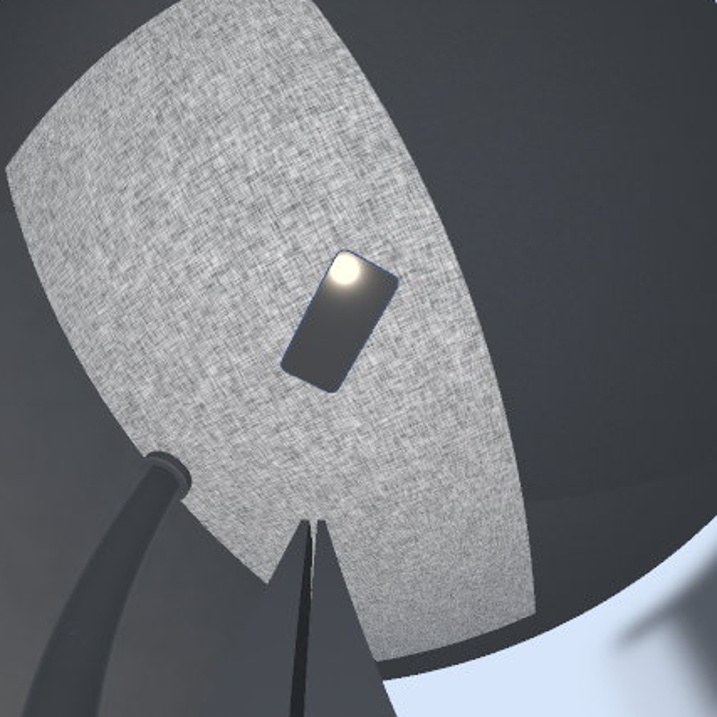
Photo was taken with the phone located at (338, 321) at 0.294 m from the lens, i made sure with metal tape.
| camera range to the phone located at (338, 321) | 0.294 m. |
